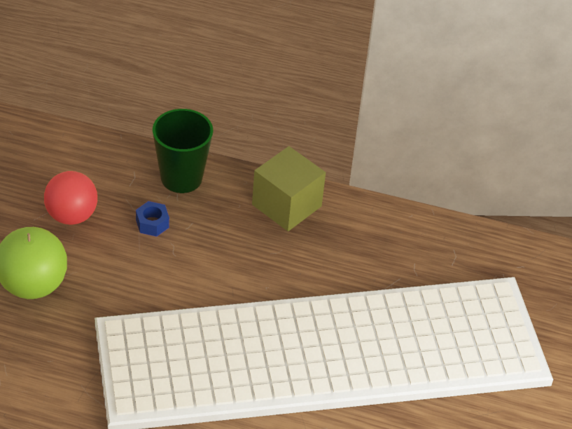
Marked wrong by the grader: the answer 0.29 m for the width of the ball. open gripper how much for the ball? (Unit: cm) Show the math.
Depth ≈ 161.6 cm
Edges: (44, 197), (96, 197)
Size in pixels = 96 − 44 = 52 px
Focal length ≈ 1540 px
Actual size = depth × size in pixels / focal length = 161.6 × 52 / 1540 = 5.5 cm
